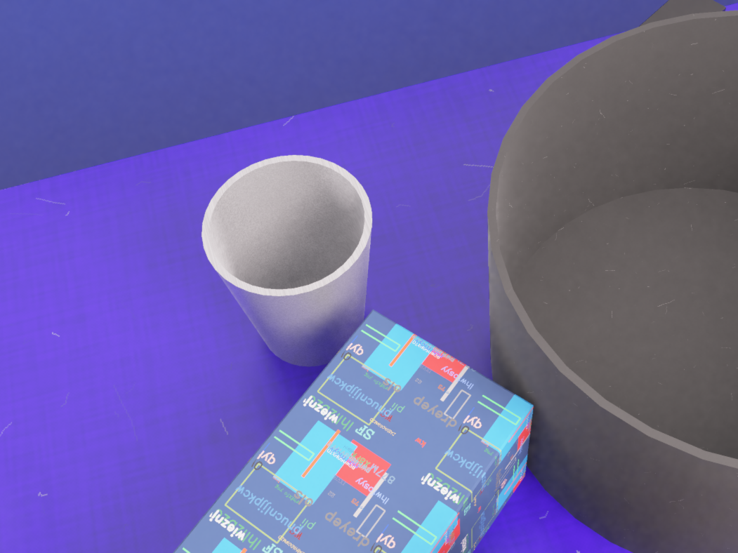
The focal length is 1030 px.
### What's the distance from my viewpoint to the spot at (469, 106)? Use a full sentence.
The spot at (469, 106) sits 21.7 in from the camera.

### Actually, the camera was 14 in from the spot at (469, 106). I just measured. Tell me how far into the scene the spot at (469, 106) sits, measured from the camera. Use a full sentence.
In camera coordinates, the spot at (469, 106) has a depth of 14 in.

